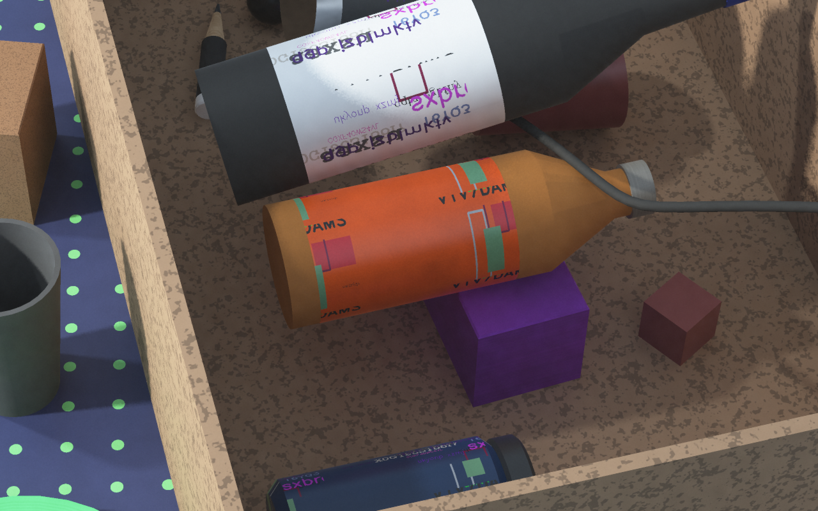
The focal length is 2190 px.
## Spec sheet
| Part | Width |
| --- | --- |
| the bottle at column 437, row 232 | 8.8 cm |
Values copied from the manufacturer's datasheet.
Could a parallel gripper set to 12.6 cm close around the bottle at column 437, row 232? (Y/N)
Y.

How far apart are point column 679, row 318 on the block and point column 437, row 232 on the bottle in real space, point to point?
22.2 cm.

